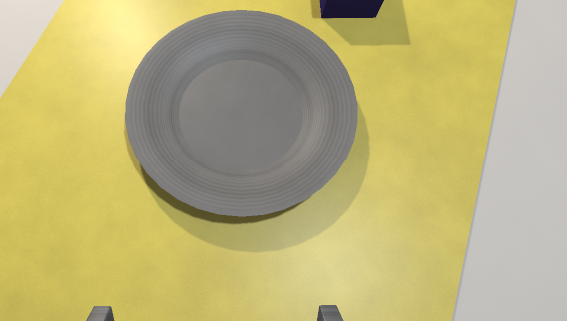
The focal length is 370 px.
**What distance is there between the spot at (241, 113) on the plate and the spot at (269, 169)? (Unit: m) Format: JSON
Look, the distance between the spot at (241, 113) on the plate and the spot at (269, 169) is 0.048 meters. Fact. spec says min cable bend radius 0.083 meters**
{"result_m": 0.048}

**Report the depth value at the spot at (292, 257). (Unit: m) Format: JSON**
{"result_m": 0.24}

